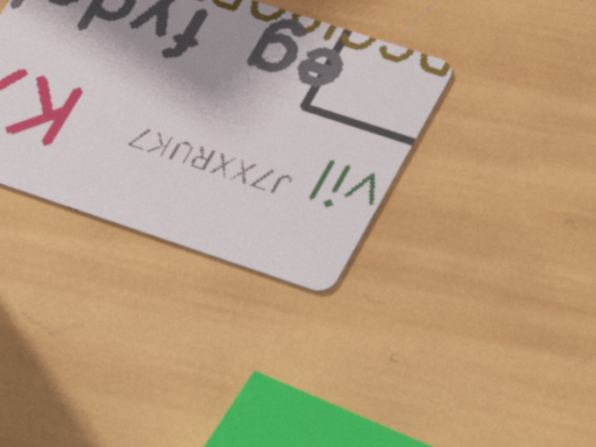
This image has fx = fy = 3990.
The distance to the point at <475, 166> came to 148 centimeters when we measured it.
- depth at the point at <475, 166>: 148 centimeters.
